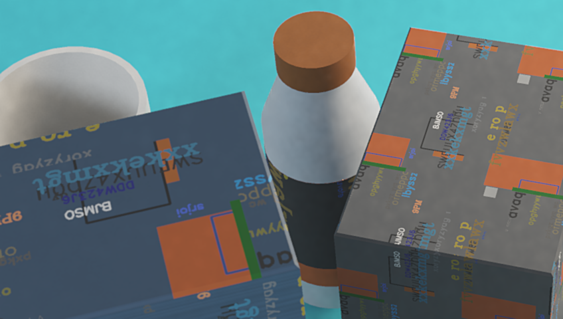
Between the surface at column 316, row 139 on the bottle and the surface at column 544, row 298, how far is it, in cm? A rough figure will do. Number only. 14
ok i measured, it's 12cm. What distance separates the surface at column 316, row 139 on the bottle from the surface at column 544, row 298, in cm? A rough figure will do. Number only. 12
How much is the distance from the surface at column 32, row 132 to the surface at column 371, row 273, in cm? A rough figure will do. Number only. 19
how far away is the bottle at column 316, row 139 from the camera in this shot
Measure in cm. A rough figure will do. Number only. 52
